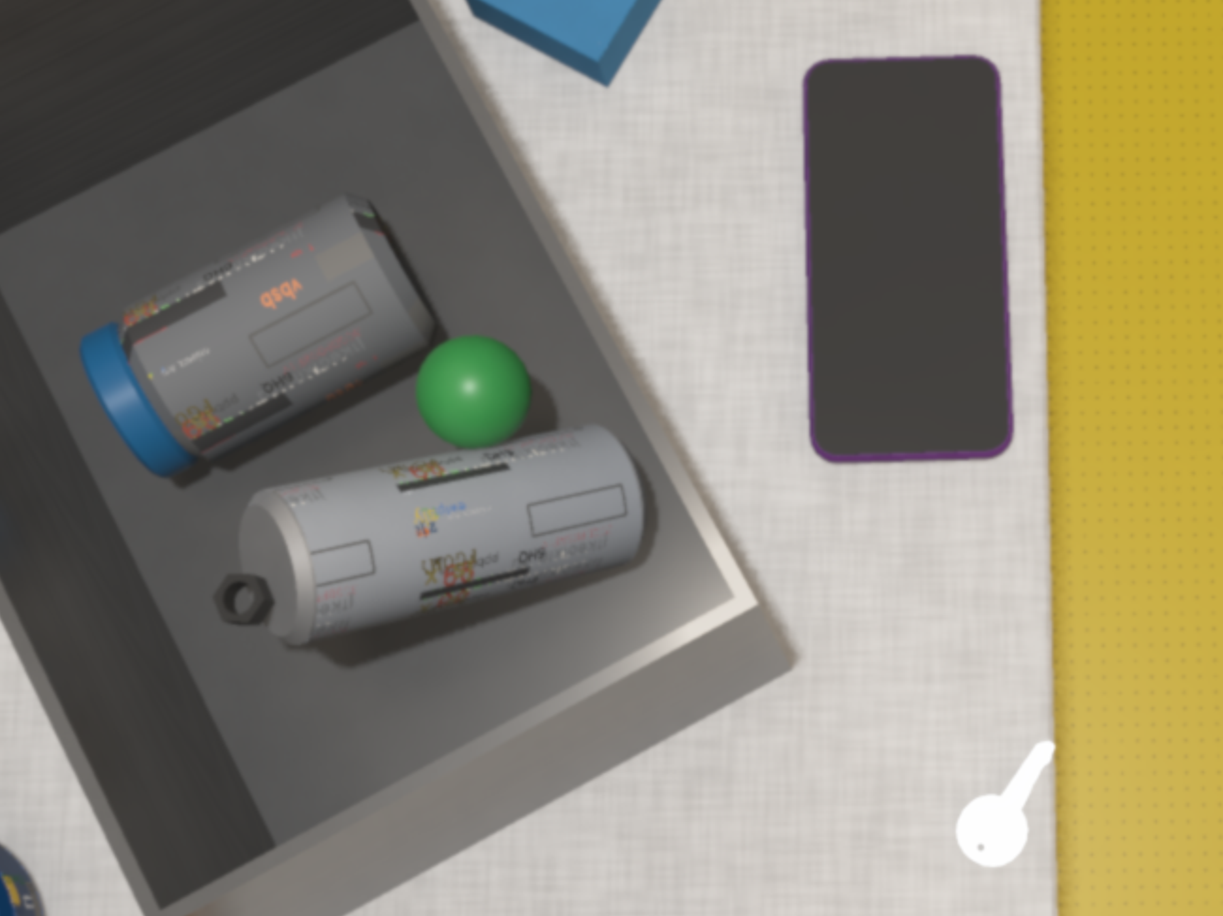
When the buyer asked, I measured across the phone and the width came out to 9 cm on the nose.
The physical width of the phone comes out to 9 cm.
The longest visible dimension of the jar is 14 cm.
